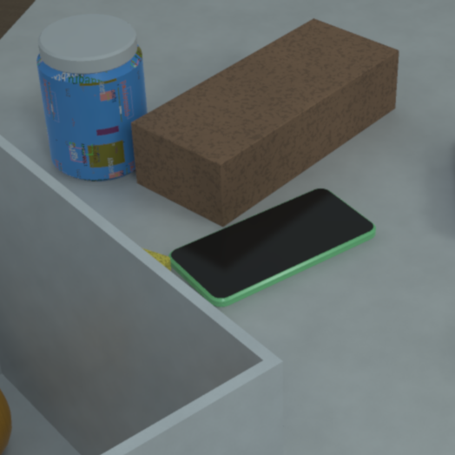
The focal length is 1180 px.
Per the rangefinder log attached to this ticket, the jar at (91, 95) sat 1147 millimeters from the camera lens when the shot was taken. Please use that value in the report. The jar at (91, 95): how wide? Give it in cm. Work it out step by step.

Distance from the camera = 114.7 cm (given)
Opposite edges: (43, 104), (145, 90)
Size in pixels = sqrt((145 - 43)^2 + (104 - 90)^2) = 103 px
Physical size = distance from the camera * size in pixels / focal length = 114.7 * 103 / 1180 = 10.0 cm
